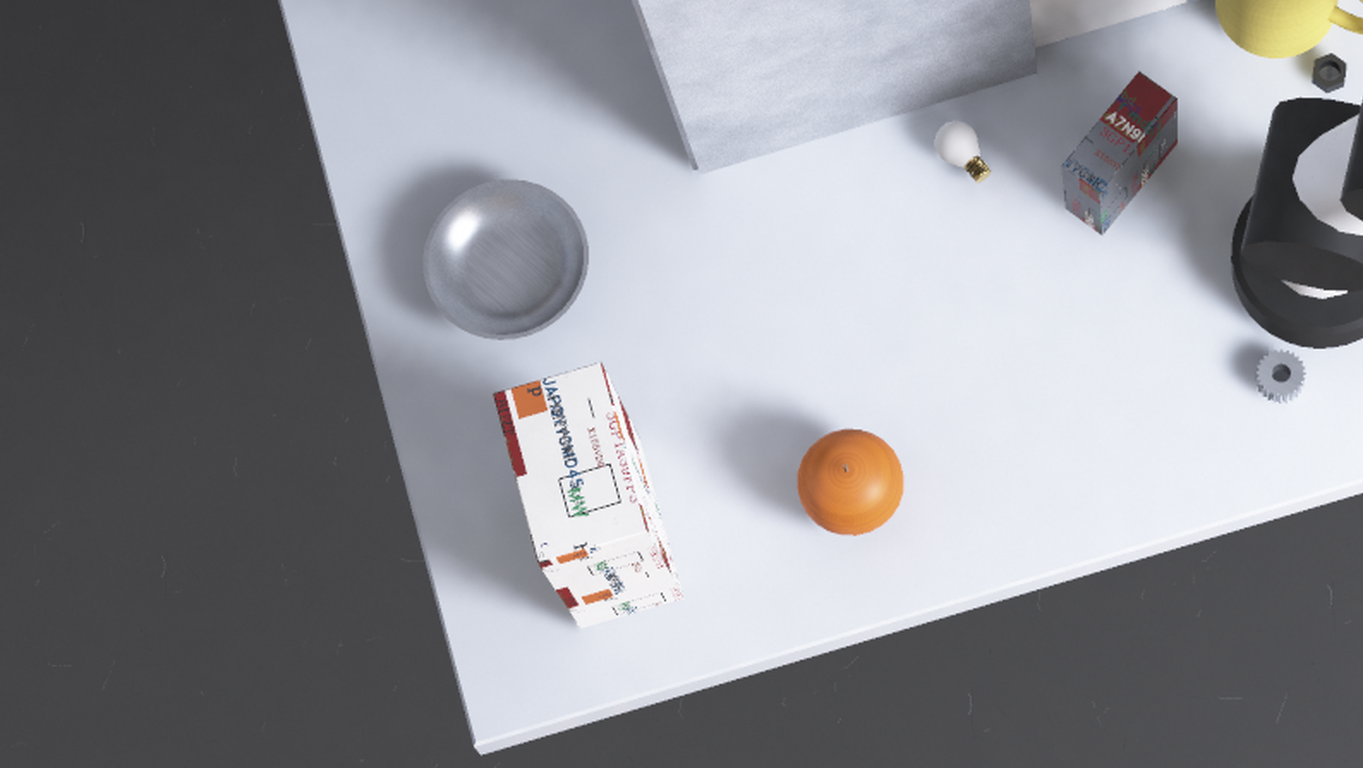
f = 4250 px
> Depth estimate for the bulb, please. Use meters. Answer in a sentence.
The depth is 2.5m.
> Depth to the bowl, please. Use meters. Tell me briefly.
2.53m or so.
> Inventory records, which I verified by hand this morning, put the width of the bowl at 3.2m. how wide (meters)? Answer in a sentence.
About 0.1m, going by the photo. Is 3.2m a typo?
